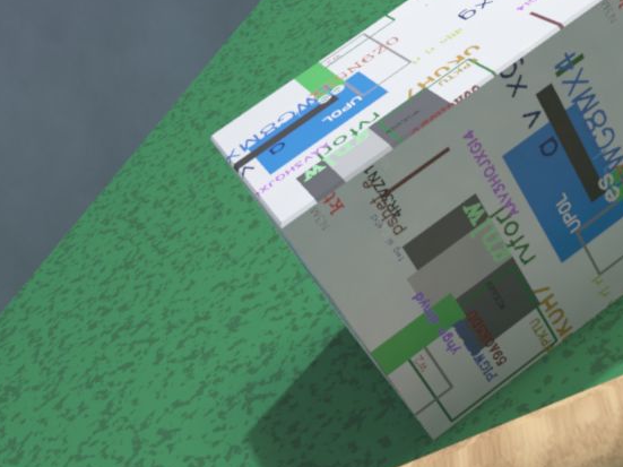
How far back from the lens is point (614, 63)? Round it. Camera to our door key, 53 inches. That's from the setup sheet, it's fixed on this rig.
10 inches

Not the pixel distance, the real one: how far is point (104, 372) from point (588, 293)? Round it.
7 inches

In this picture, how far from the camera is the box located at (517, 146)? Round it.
10 inches

